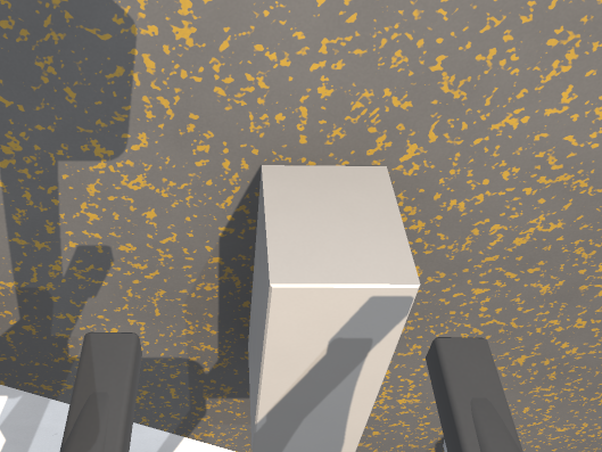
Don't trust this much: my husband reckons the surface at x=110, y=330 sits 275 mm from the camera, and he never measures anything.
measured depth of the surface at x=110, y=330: 221 mm
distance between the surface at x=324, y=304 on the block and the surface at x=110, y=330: 108 mm
